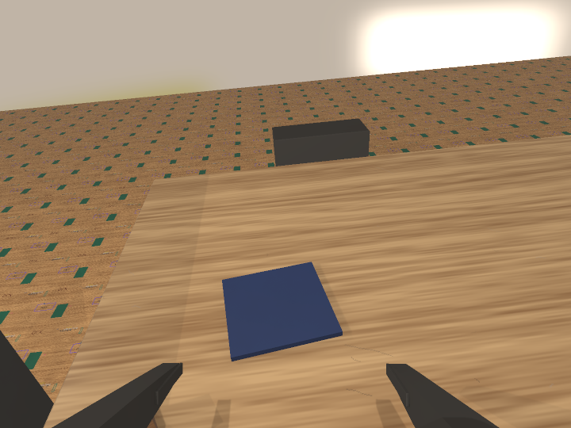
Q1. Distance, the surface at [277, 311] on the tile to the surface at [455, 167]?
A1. Around 0.339 meters, point to point.

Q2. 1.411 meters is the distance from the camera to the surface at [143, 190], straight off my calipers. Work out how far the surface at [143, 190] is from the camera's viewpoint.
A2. 1.411 meters.

